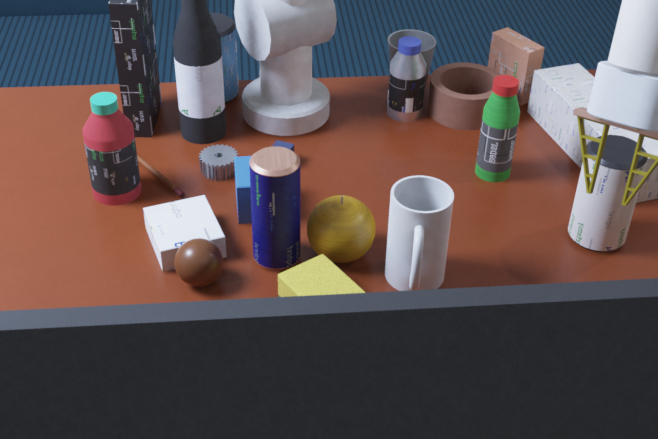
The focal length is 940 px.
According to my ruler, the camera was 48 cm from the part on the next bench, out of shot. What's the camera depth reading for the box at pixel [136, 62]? Looks like 118 cm.
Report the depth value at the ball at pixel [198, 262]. Estimated at 98.6 cm.
